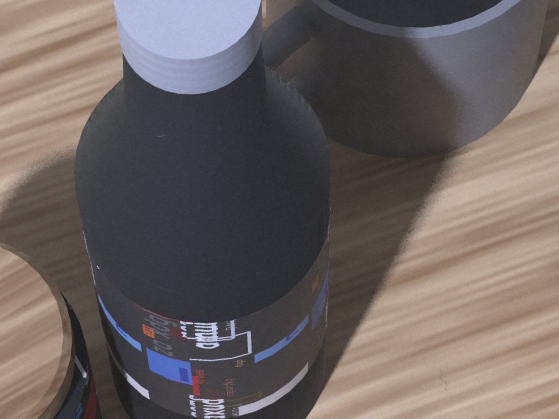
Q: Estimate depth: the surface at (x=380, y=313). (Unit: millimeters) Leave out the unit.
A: 779
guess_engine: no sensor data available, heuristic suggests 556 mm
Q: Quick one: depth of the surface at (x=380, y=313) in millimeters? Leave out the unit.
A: 779
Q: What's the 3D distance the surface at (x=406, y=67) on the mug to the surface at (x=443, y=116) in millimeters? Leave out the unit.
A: 37
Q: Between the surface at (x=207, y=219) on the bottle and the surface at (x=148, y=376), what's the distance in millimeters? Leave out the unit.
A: 102
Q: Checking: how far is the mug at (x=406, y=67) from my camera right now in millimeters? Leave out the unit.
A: 739
